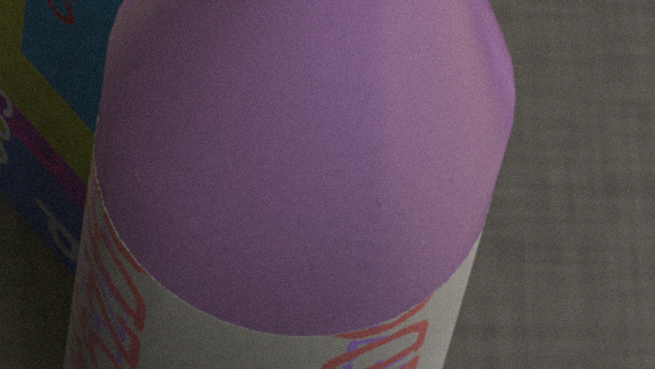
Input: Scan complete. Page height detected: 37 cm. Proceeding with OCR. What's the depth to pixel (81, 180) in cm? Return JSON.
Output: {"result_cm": 80.1}
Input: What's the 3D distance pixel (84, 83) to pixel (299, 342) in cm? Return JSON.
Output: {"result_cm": 9.2}
